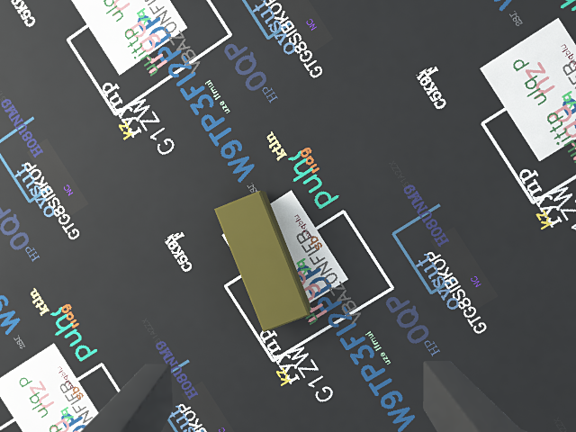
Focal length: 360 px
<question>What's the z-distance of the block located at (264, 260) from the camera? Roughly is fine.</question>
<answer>Estimated at 0.24 m.</answer>
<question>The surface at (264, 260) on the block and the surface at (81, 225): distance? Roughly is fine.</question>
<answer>Just about 0.15 m.</answer>
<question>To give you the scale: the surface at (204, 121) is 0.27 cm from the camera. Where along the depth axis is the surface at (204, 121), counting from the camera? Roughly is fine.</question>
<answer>It looks closer to 0.27 m, so I'd double-check that 0.27 cm.</answer>
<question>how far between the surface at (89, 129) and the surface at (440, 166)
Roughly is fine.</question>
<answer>~0.26 m</answer>
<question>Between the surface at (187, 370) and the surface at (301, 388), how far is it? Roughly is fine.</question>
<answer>They're about 0.09 m apart.</answer>
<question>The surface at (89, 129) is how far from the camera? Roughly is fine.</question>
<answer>Its depth is about 0.27 m.</answer>
